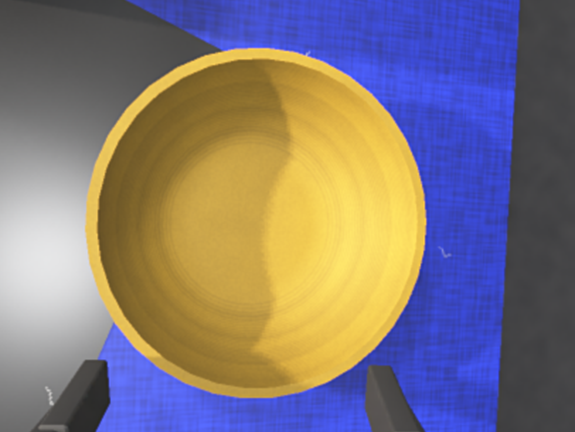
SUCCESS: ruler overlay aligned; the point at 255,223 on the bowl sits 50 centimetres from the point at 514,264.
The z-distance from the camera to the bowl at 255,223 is 22 centimetres.
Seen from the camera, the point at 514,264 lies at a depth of 63 centimetres.
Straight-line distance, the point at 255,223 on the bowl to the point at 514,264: 50 centimetres.
